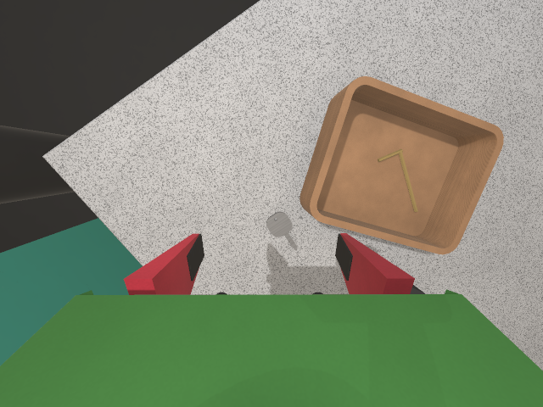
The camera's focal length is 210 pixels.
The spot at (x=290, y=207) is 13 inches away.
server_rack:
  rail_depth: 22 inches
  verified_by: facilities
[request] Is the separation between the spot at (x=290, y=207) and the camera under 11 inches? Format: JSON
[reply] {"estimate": false}
